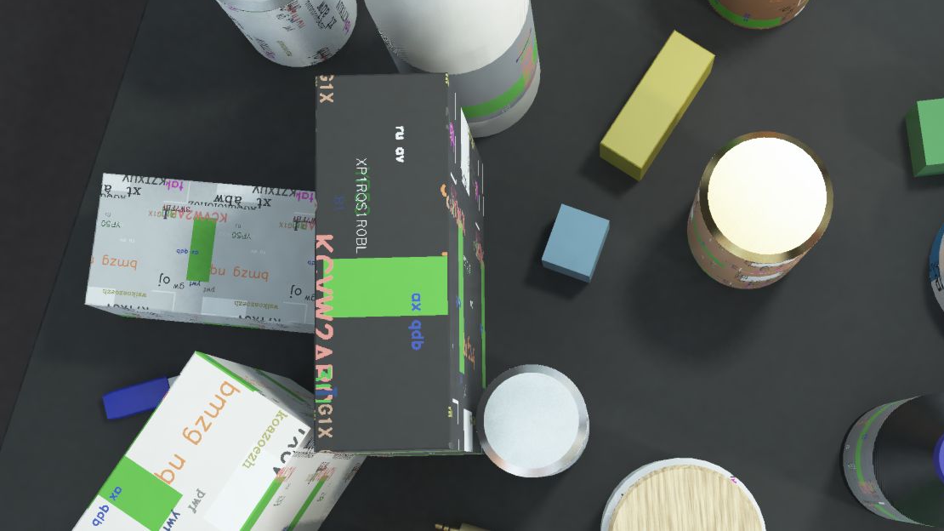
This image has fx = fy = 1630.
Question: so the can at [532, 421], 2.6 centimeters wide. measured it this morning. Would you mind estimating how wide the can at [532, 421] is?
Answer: 2.6 centimeters

